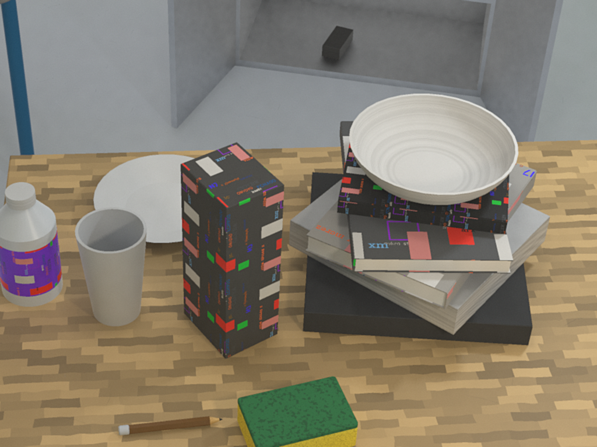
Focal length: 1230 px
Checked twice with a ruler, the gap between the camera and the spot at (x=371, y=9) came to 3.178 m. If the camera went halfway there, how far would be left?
That comes to 1.589 m.
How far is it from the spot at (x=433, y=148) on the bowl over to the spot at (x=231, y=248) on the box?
0.303 m
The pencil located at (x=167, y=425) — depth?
The camera is 1.24 m from the pencil located at (x=167, y=425).
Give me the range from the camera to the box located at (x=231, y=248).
1.224 m.
